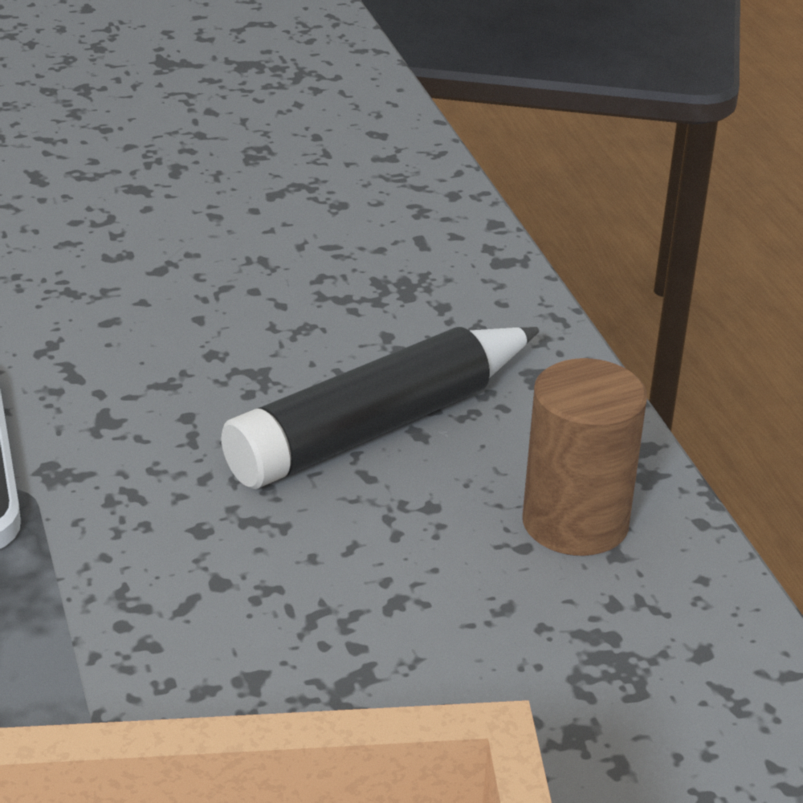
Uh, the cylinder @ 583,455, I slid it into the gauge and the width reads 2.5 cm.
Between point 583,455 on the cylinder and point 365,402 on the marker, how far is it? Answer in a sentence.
The Euclidean distance from point 365,402 on the marker to point 583,455 on the cylinder measures 6.5 cm.
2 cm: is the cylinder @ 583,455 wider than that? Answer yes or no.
yes
